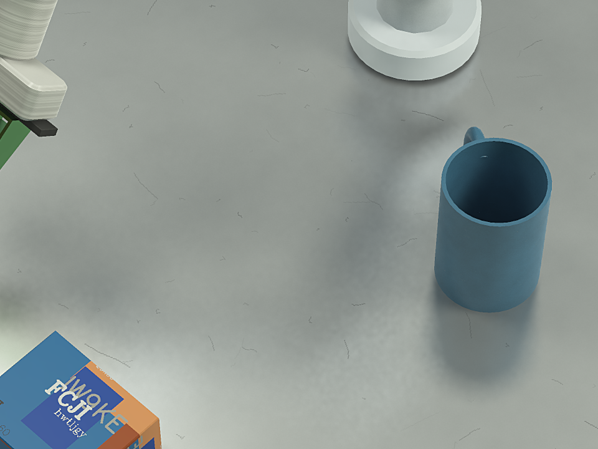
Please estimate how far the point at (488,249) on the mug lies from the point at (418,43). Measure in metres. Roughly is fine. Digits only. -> 0.2
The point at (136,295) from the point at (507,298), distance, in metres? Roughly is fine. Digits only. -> 0.3
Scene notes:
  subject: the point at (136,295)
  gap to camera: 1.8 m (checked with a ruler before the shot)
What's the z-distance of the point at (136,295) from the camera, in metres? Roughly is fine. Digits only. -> 1.8
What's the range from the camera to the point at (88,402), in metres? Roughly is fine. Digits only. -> 1.7
